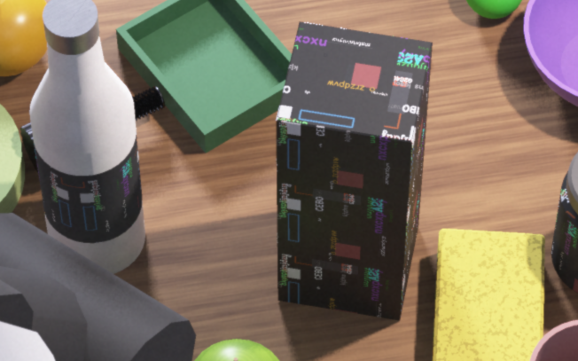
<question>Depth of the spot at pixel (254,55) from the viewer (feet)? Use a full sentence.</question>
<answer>The camera sees the spot at pixel (254,55) at a depth of 6 feet.</answer>
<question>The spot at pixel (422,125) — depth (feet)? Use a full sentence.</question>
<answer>The spot at pixel (422,125) has a depth from the camera of 5 feet.</answer>
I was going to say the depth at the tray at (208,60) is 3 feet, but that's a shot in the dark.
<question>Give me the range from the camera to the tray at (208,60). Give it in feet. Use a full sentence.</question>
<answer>The tray at (208,60) has a depth from the camera of 6 feet.</answer>
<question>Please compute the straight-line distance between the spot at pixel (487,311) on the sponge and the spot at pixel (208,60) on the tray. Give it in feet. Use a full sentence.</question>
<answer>From the spot at pixel (487,311) on the sponge to the spot at pixel (208,60) on the tray it is 1 foot.</answer>
